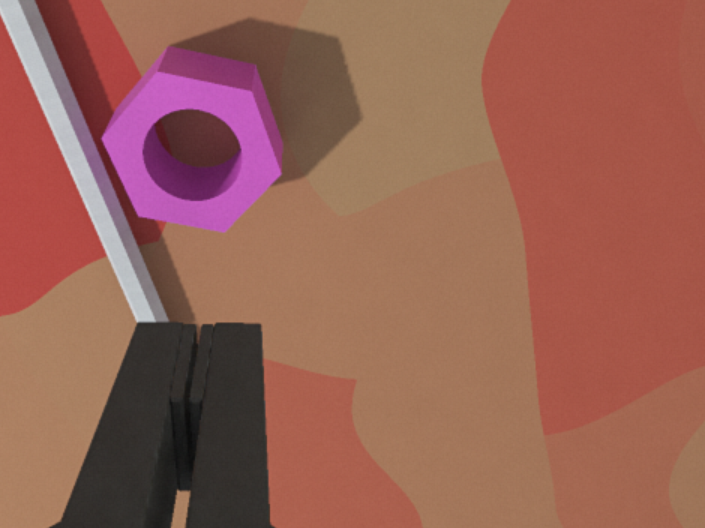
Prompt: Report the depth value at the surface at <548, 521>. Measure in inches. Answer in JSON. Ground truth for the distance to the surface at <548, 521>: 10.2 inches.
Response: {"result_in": 10.2}

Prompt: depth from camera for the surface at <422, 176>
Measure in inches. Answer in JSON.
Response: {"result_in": 7.8}

